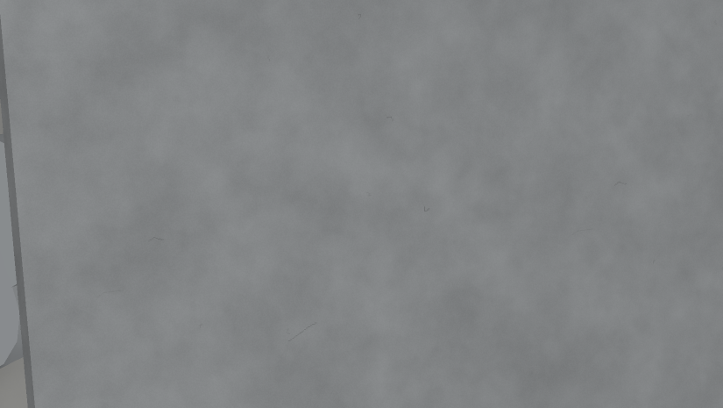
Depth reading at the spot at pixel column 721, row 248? about 1.405 meters
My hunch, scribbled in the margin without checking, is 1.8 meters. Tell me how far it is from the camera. about 1.405 meters
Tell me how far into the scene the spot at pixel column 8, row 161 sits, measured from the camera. about 1.185 meters
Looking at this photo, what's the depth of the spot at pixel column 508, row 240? about 1.328 meters
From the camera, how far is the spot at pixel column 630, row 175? about 1.365 meters
